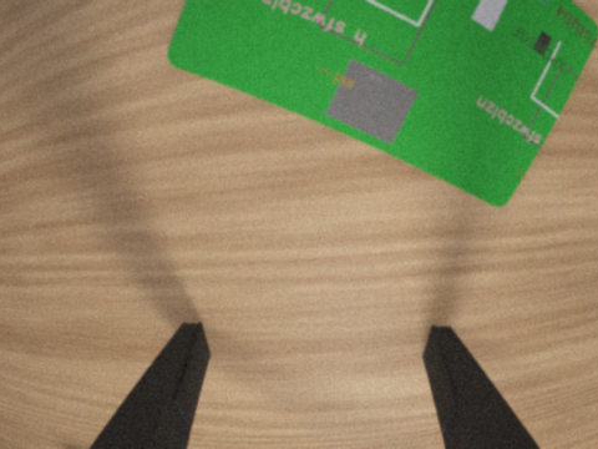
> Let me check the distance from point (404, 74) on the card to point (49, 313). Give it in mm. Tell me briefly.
Looks like 135 millimeters.
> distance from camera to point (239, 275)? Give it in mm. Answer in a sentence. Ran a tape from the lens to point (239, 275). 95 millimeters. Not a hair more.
The depth is 95 millimeters.
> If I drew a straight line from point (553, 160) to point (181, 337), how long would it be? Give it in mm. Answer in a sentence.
I get 110 millimeters.
